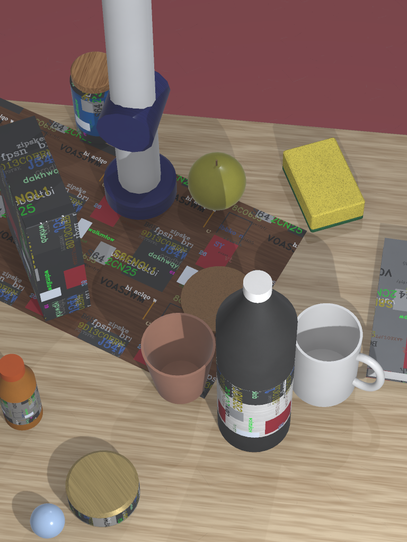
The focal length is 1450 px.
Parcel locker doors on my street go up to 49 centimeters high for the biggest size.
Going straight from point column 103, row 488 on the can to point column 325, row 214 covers 47 centimeters.
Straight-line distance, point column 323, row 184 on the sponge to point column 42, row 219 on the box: 41 centimeters.
